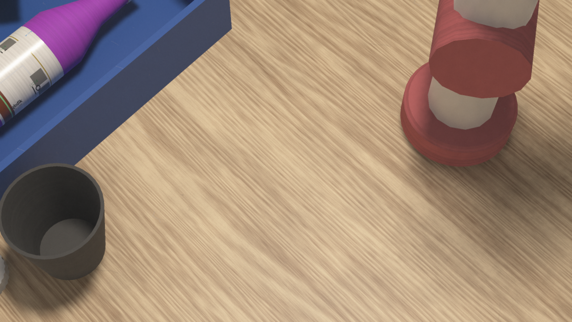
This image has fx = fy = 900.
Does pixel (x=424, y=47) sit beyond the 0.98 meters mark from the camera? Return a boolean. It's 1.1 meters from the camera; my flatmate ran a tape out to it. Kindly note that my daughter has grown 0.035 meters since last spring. True.
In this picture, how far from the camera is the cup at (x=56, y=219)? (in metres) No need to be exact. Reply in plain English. Depth: 0.98 meters.
